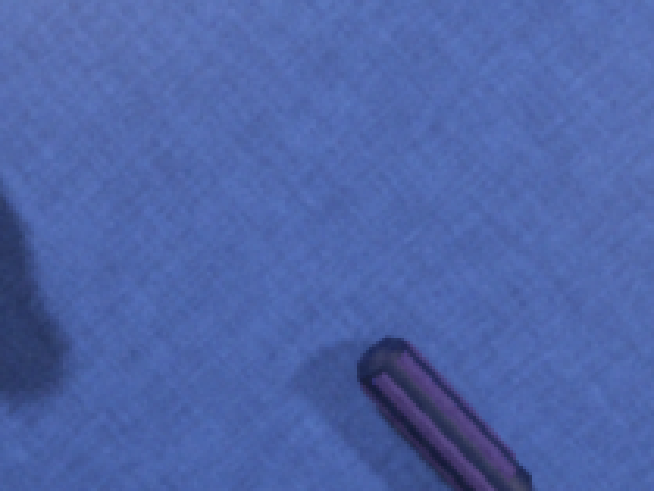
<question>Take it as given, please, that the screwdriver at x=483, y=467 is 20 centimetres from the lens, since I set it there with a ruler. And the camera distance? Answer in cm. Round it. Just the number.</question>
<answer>20</answer>
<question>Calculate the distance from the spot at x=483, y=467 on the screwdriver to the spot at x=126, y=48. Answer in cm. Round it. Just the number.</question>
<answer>16</answer>
